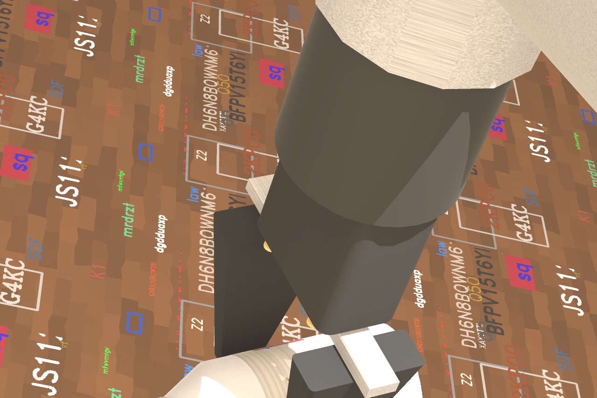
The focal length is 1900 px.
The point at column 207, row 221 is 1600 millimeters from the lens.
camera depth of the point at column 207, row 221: 1600 millimeters.
